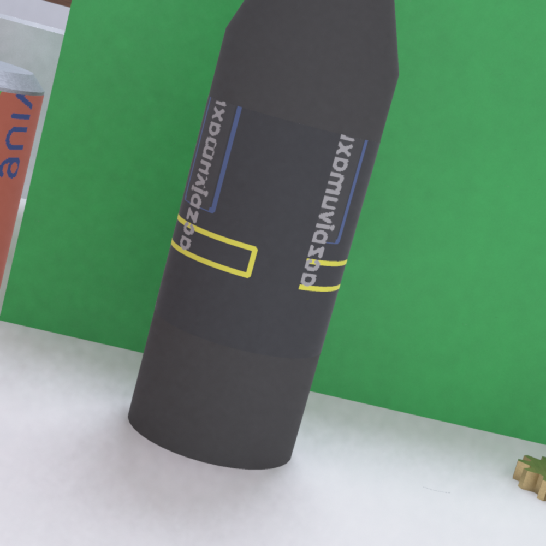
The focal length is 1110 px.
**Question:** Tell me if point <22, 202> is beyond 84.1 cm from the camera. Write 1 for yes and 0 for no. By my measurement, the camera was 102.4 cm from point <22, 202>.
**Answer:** 1

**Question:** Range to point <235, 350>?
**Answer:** 49.1 cm

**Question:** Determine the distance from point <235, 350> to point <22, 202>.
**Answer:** 58.3 cm

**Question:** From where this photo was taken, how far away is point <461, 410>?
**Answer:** 67.3 cm

